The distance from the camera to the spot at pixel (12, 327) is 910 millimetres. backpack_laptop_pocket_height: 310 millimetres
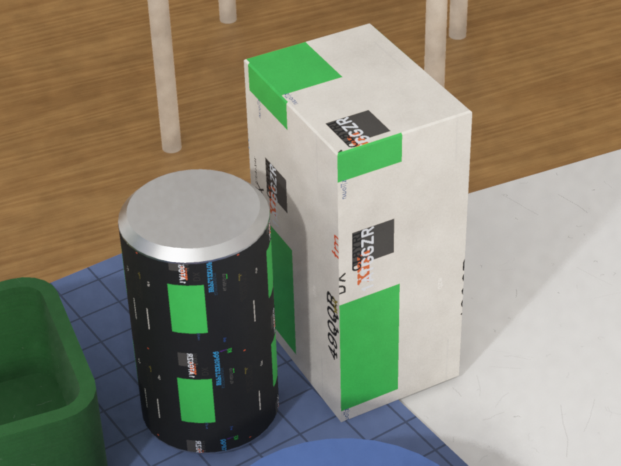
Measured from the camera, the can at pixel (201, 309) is 810 millimetres away.
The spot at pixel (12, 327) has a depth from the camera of 910 millimetres.
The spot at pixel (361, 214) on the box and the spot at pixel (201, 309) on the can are 100 millimetres apart.
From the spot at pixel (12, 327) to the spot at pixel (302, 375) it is 179 millimetres.
